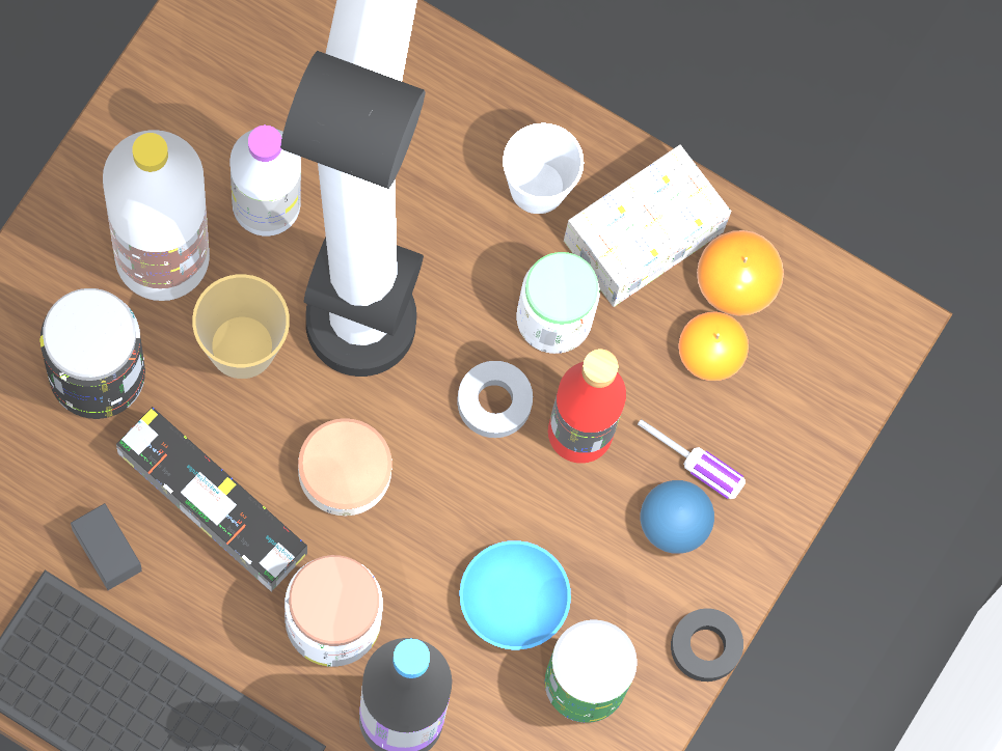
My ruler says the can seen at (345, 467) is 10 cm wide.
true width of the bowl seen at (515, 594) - 12 cm
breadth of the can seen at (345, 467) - 10 cm
